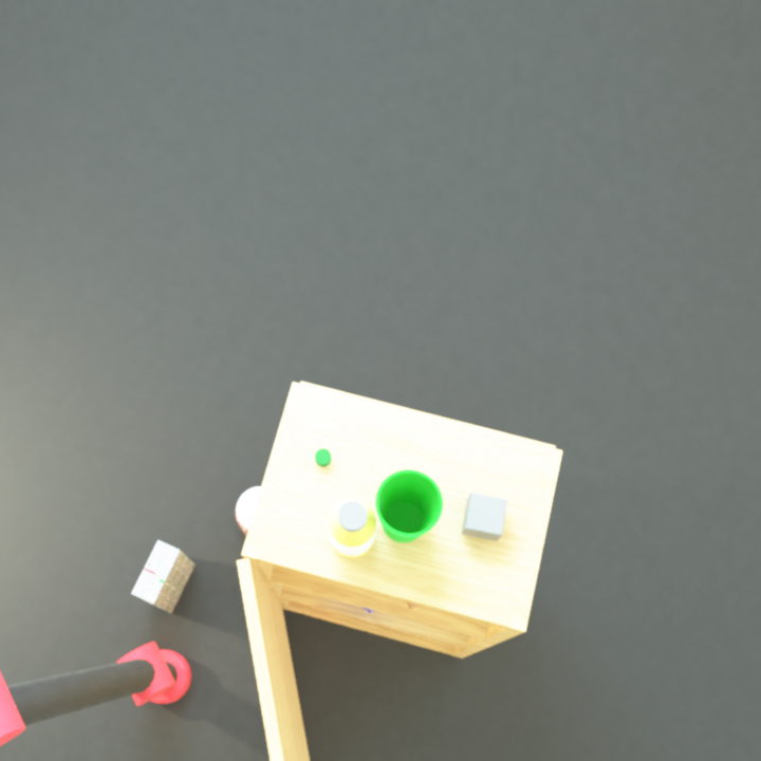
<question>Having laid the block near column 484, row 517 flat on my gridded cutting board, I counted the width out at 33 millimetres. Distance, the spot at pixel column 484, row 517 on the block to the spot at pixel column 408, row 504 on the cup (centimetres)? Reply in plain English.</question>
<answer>It comes to 6.9 cm.</answer>
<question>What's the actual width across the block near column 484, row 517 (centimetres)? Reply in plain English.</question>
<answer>3.3 cm wide.</answer>
